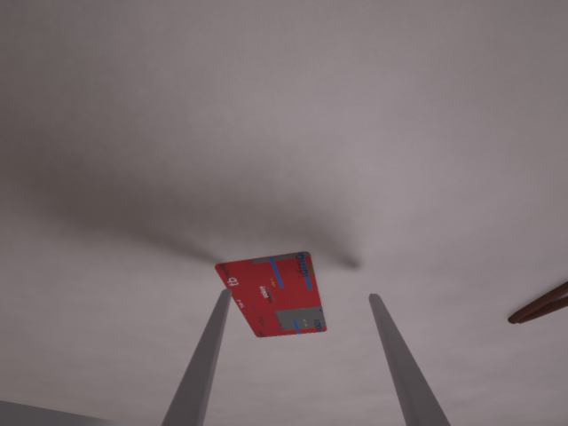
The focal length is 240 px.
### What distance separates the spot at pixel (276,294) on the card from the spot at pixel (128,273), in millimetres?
88

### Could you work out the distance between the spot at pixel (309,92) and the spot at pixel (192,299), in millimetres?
139

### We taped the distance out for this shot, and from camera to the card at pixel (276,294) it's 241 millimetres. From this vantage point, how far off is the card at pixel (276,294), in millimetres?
241

